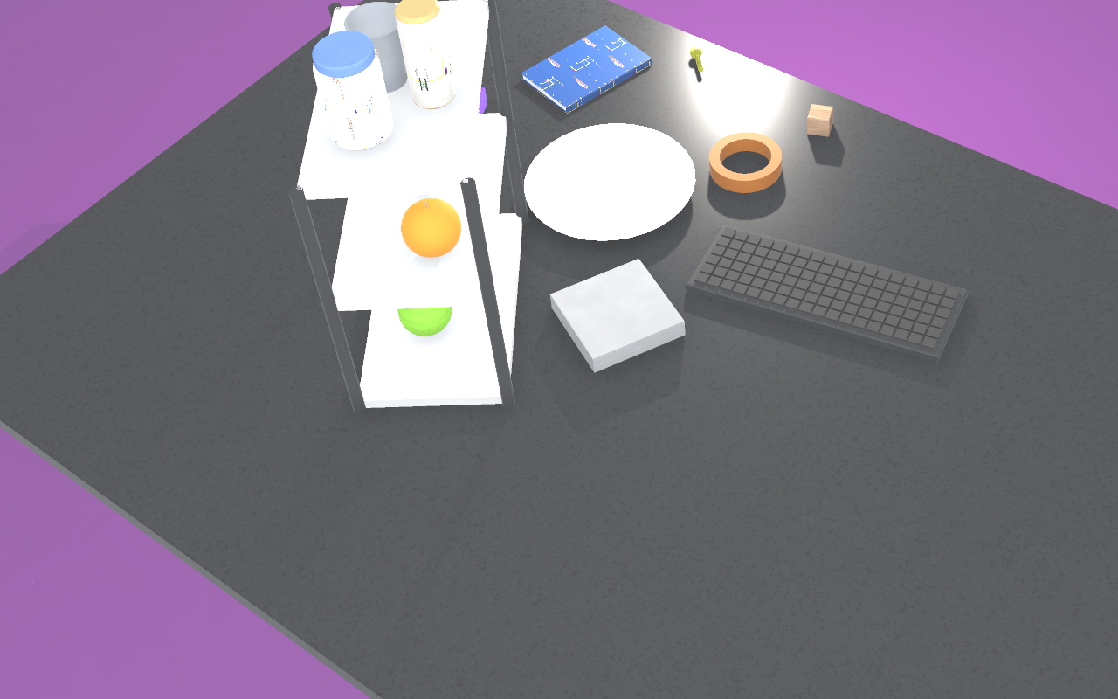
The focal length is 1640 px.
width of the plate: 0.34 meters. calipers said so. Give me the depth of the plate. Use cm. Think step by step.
Real span ≈ 34.0 cm (given)
Opposite edges: (524, 187), (695, 177)
Span in the image = √((695 - 524)² + (187 - 177)²) = 171 px
Depth = focal length · real span / span in the image = 1640 · 34.0 / 171 = 326.1 cm
